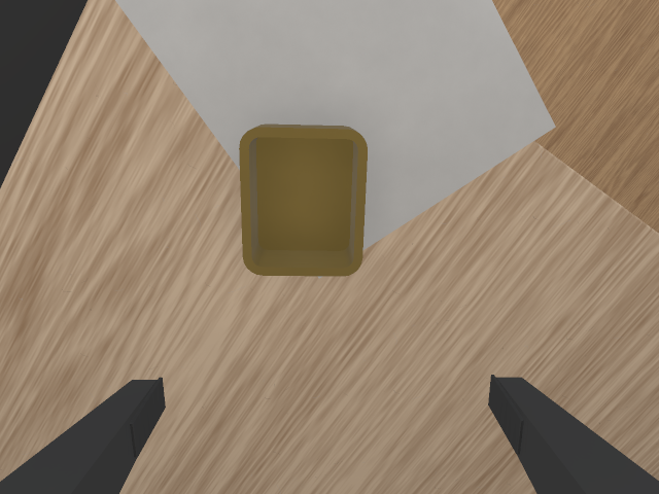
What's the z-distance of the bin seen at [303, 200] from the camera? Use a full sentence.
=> The z-distance from the camera to the bin seen at [303, 200] is 430 mm.
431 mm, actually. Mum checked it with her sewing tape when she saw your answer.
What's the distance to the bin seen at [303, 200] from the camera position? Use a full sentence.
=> Measured from the camera, the bin seen at [303, 200] is 431 mm away.
